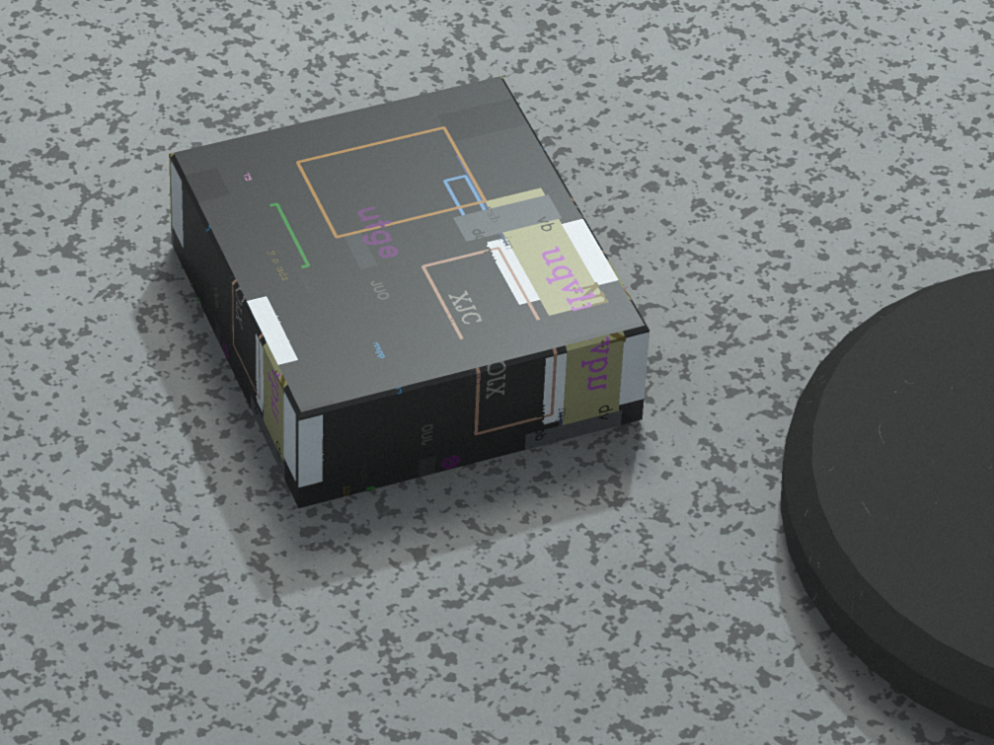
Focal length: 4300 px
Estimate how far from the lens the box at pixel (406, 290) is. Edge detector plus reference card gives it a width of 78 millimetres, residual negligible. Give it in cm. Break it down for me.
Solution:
Physical span ≈ 7.8 cm (your figure)
Opposite edges: (217, 335), (595, 237)
Span in the image = √((595 − 217)² + (335 − 237)²) = 390 px
Depth = focal length × physical span ÷ span in the image = 4300 × 7.8 ÷ 390 = 86.0 cm
